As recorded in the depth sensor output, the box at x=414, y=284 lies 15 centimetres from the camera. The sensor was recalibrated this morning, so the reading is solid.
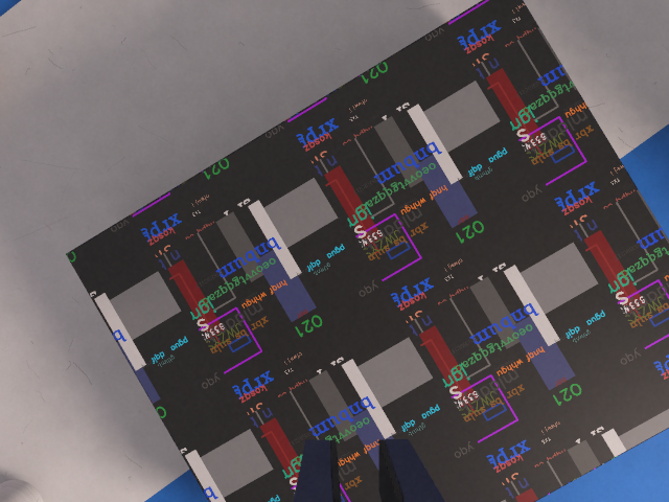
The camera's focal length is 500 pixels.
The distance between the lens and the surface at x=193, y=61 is 19.6 centimetres.
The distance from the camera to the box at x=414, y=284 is 15 centimetres.
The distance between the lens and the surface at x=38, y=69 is 19.7 centimetres.
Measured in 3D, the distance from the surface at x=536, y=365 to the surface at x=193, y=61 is 16.5 centimetres.
